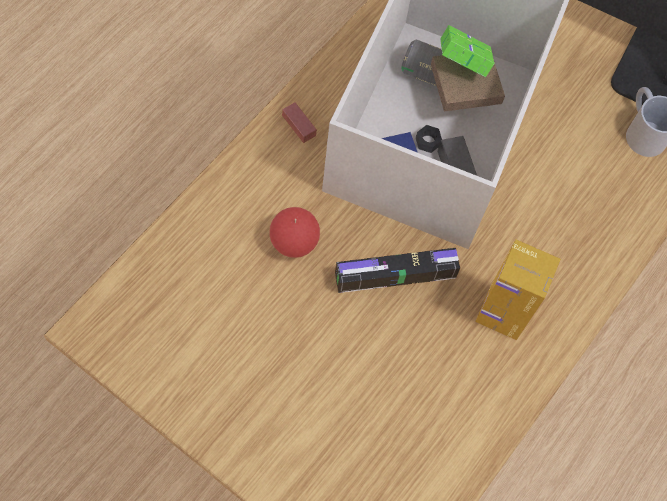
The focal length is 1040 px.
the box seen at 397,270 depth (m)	1.64
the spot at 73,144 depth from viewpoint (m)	2.65
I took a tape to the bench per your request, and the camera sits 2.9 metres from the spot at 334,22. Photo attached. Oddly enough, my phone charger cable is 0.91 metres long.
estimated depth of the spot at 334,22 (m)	2.9
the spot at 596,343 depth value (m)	2.56
